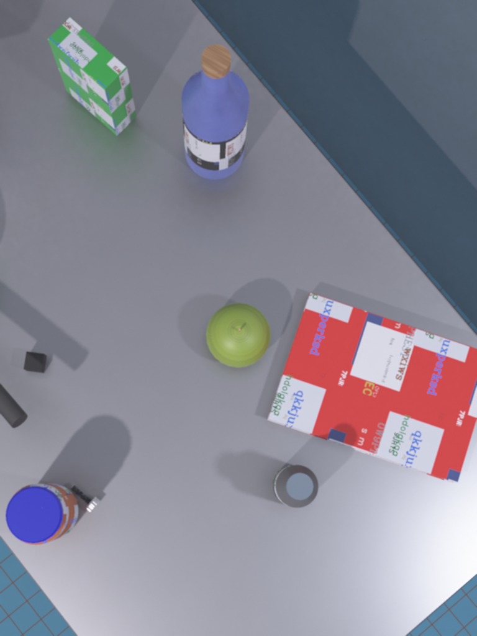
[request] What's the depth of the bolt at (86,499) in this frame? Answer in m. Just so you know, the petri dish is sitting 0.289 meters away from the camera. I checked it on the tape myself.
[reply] around 1.272 meters
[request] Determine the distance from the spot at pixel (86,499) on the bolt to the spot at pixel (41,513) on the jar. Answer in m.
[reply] around 0.126 meters
